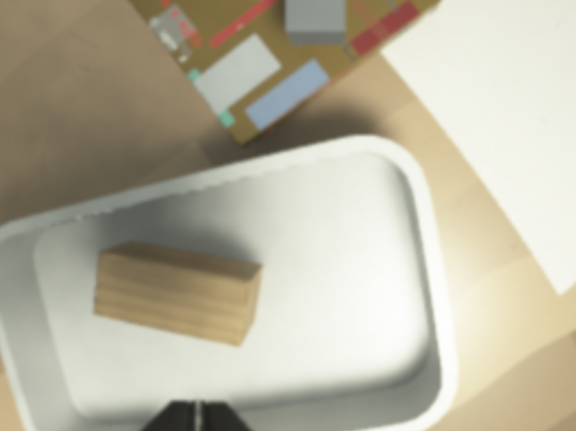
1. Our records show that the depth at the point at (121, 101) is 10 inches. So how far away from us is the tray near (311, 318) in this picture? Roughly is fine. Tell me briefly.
Along the camera's viewing axis, the tray near (311, 318) is 10 inches out.
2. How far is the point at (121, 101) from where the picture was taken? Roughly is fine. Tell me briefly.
The point at (121, 101) is at a depth of 10 inches.
